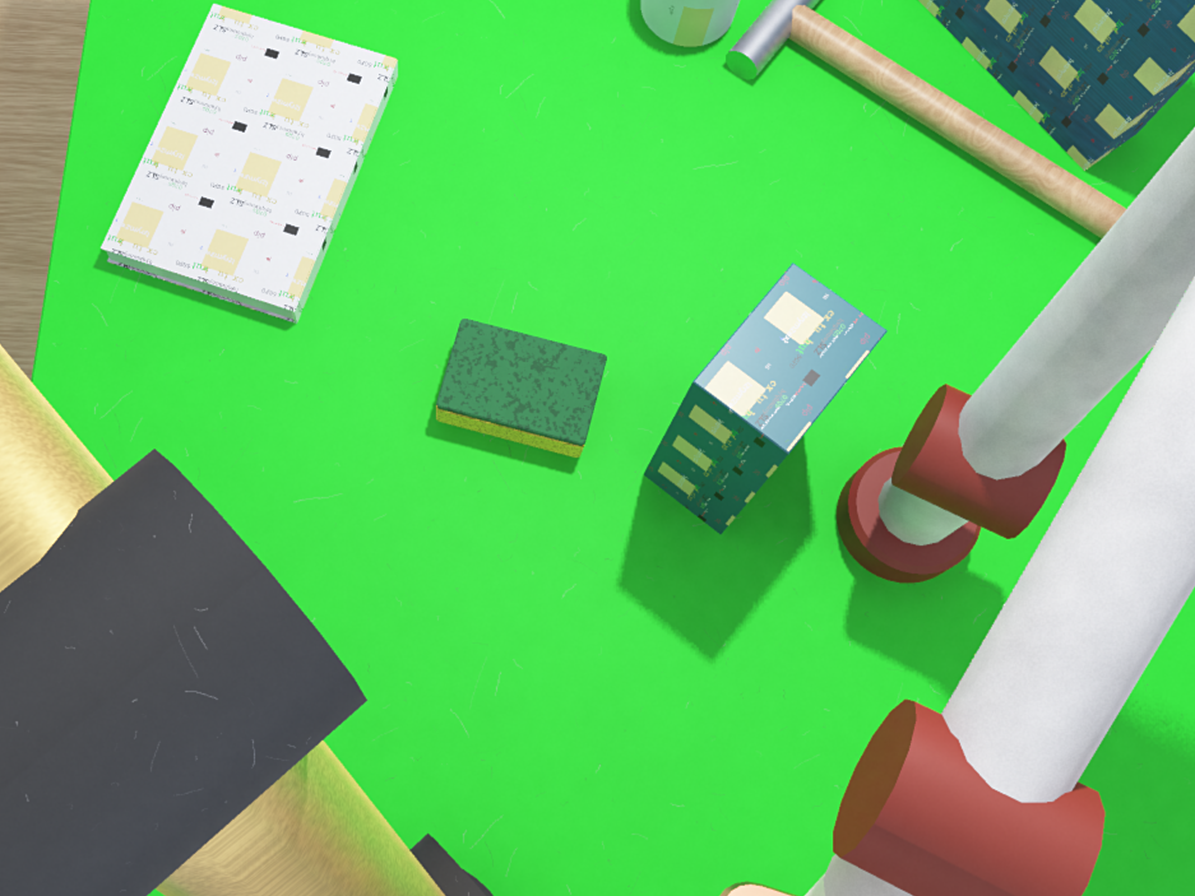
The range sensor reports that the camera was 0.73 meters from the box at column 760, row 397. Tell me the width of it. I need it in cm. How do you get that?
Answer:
Depth ≈ 73.0 cm (as stated)
Opposite edges: (712, 359), (804, 434)
Size in pixels = sqrt((804 - 712)^2 + (434 - 359)^2) = 119 px
Focal length ≈ 1400 px
True size = depth * size in pixels / focal length = 73.0 * 119 / 1400 = 6.2 cm
